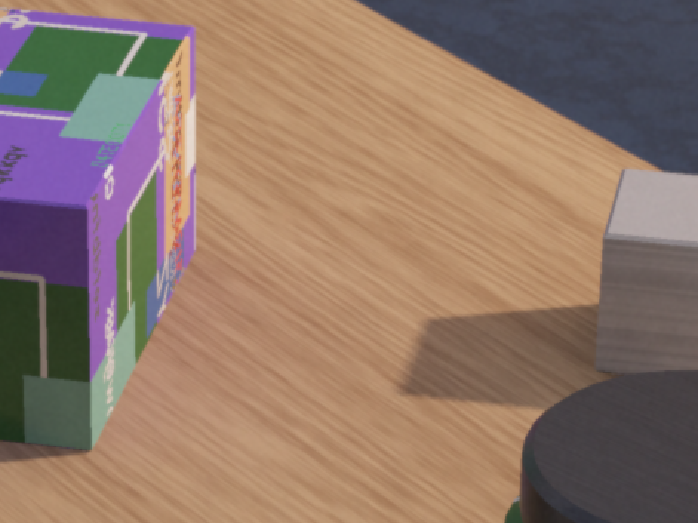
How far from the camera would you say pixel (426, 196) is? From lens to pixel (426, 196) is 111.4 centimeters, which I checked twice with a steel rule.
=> 111.4 centimeters
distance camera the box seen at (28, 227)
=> 93.8 centimeters
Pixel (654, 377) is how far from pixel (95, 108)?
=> 32.6 centimeters
